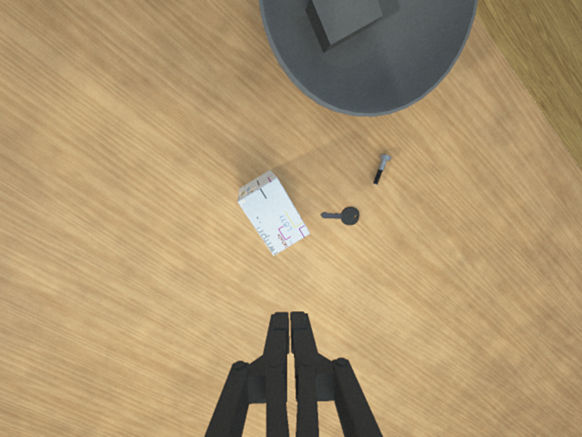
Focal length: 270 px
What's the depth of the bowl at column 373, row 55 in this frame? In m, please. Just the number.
0.311
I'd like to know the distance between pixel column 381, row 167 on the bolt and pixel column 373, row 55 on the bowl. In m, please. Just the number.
0.128
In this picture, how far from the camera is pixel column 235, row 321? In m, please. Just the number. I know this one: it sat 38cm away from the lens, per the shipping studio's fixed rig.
0.38
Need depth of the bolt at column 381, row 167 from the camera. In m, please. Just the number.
0.343
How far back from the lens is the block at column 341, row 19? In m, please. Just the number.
0.272
